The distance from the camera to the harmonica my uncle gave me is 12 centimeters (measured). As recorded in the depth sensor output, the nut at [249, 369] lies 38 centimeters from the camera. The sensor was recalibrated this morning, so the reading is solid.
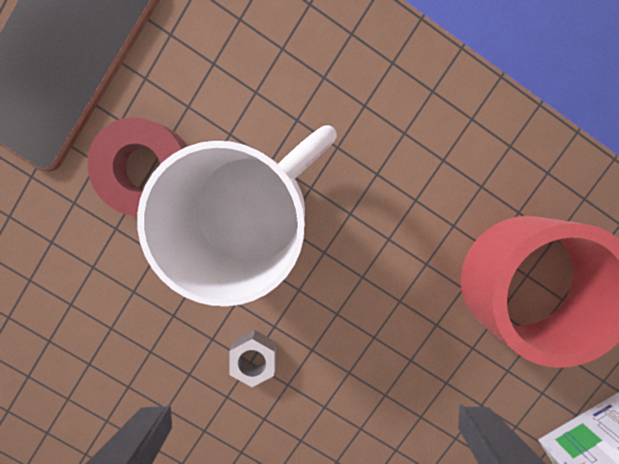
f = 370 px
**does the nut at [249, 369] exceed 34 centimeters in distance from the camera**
Yes

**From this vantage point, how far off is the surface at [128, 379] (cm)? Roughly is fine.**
39 centimeters

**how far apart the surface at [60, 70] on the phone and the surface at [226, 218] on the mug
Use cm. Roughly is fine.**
20 centimeters

